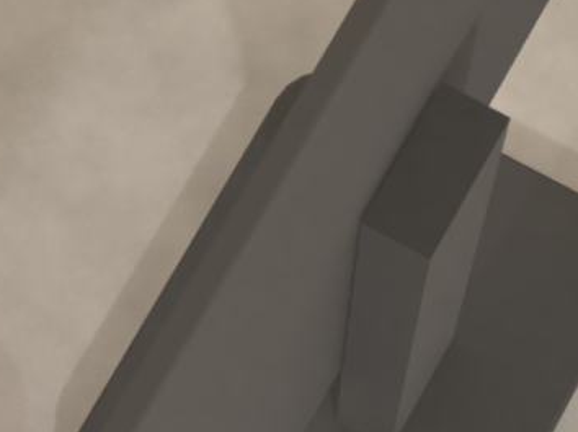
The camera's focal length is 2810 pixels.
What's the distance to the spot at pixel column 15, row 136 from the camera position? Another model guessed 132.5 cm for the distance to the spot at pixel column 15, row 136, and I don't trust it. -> 120.1 cm or so.
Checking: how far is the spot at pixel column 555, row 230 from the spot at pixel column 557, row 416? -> 8 cm or so.
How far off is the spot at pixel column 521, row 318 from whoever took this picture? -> The spot at pixel column 521, row 318 sits about 116.9 cm away.
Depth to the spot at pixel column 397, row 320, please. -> Roughly 97.4 cm from the viewpoint.
